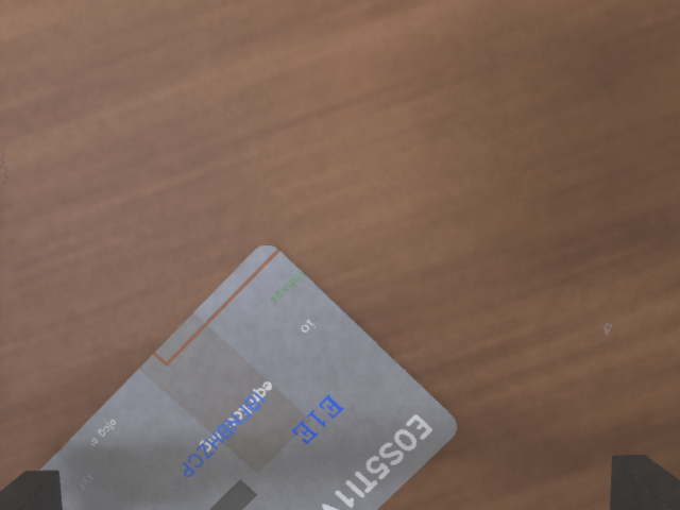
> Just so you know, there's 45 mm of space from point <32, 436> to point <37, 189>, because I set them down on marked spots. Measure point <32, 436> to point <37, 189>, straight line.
The answer is 45 mm.
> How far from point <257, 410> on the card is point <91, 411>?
Straight line: 30 mm.
